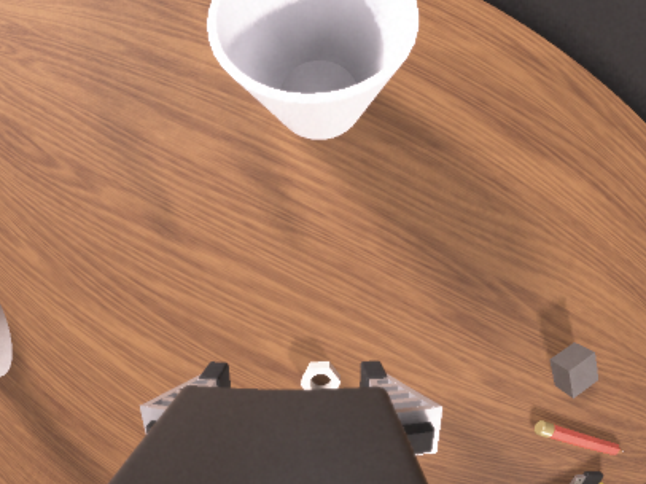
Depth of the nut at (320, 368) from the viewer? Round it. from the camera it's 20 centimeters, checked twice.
20 centimeters
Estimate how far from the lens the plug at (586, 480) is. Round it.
21 centimeters
